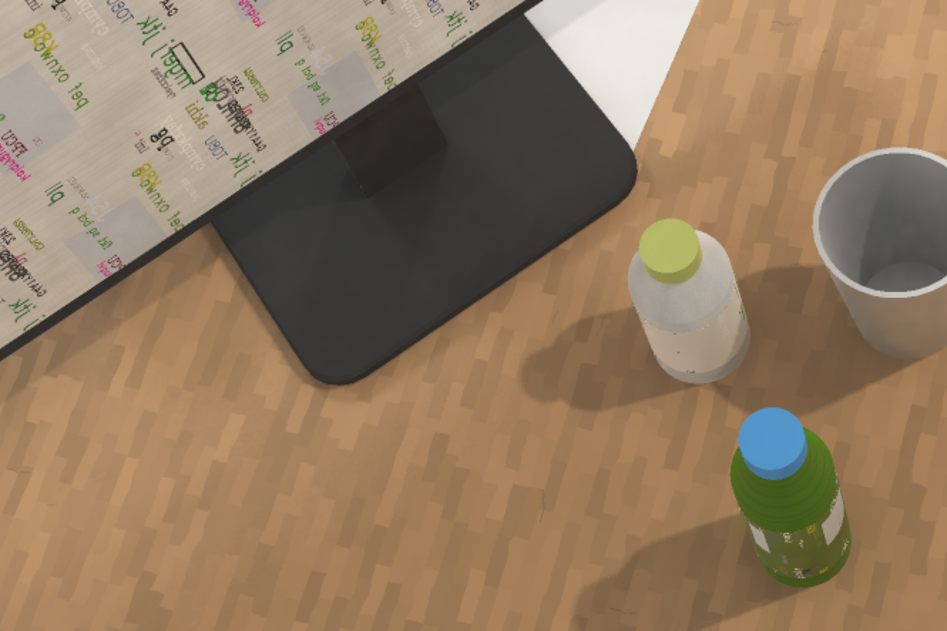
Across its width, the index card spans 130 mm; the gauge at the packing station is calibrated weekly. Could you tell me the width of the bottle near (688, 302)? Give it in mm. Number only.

51

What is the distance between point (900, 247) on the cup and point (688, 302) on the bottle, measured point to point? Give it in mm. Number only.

138

